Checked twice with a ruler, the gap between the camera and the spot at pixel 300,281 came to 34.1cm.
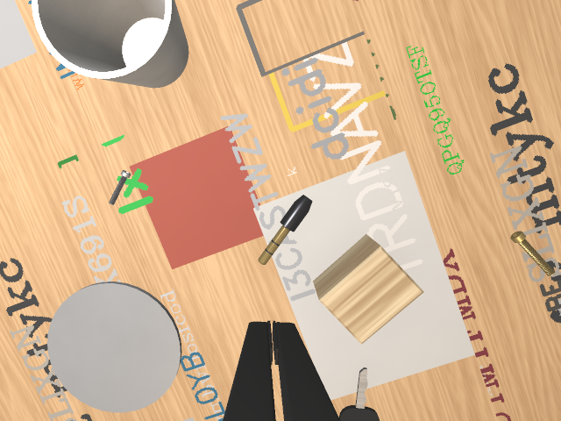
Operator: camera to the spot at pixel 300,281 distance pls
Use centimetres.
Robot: According to the information above, 34.1cm.
